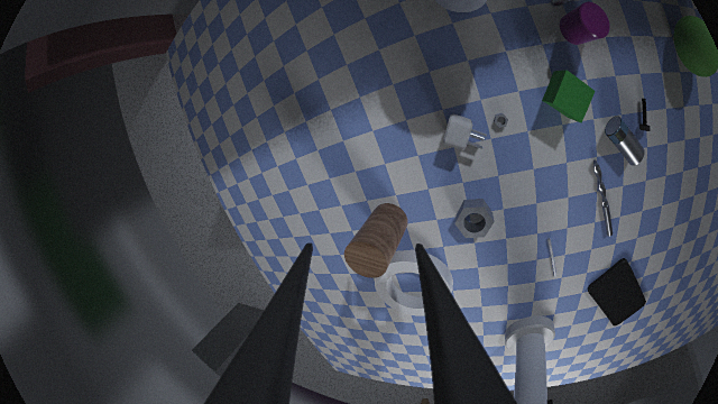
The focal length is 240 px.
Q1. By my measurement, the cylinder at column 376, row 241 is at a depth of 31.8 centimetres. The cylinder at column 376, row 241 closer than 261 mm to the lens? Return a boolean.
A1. False

